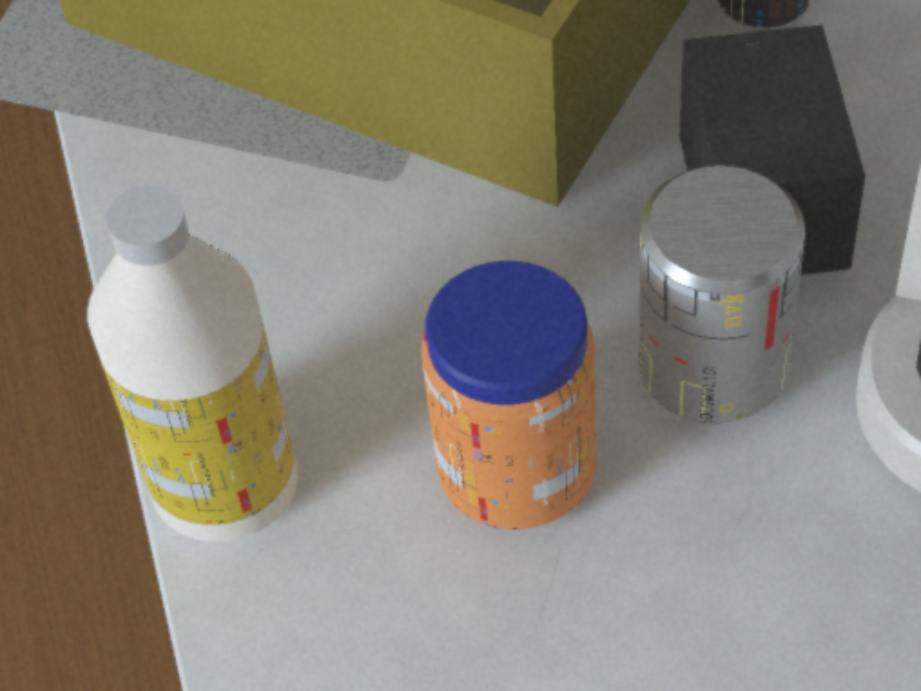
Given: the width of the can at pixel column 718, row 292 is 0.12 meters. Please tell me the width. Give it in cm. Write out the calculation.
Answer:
Physical size ≈ 12.0 cm (from the question)
So the width is 12.0 cm.
